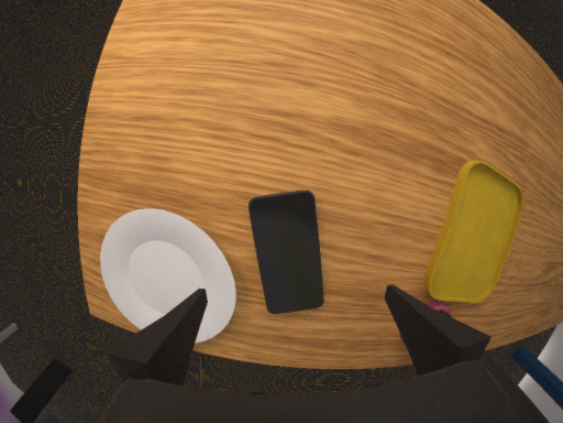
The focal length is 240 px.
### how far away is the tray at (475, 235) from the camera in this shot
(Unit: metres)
Along the camera's viewing axis, the tray at (475, 235) is 0.276 m out.

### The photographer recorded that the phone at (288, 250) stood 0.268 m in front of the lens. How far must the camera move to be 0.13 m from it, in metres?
That comes to 0.138 m.

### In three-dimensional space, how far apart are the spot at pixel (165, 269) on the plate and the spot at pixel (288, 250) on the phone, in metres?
From the spot at pixel (165, 269) on the plate to the spot at pixel (288, 250) on the phone it is 0.157 m.

